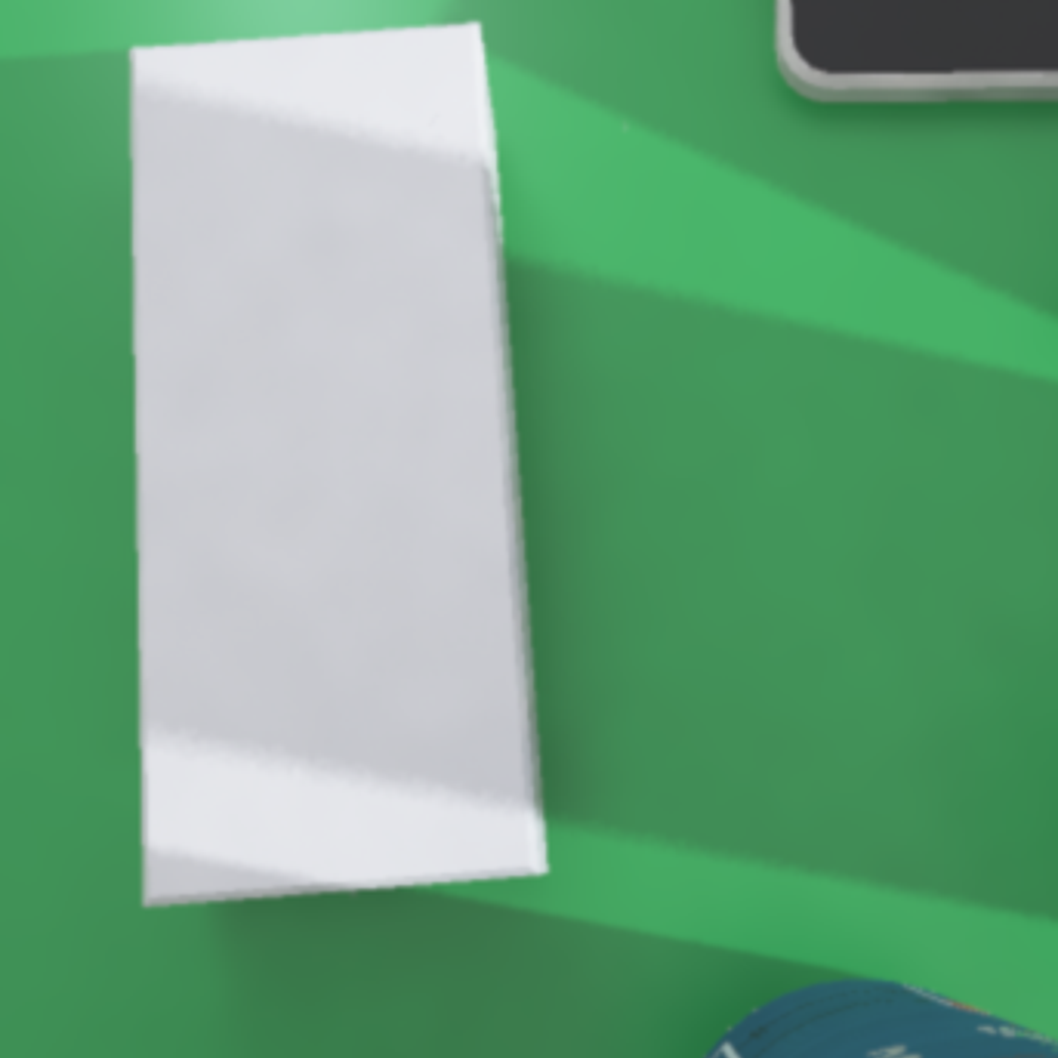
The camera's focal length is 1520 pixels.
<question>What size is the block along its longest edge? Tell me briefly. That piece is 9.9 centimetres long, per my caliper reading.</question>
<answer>The span of the block along its longest direction is 9.9 centimetres.</answer>
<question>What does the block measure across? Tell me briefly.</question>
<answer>The physical width of the block comes out to 4.2 centimetres.</answer>
